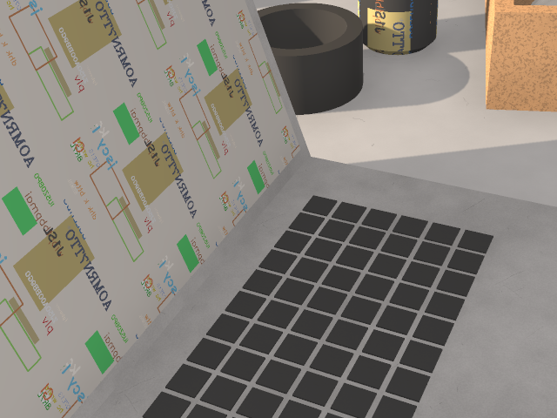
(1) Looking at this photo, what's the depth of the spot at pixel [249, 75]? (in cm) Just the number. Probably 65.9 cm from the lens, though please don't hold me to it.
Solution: 48.7
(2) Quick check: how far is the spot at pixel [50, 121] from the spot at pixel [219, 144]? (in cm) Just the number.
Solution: 12.1
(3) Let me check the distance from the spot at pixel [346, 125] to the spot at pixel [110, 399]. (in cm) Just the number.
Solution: 29
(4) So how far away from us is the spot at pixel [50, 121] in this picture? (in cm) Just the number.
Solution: 36
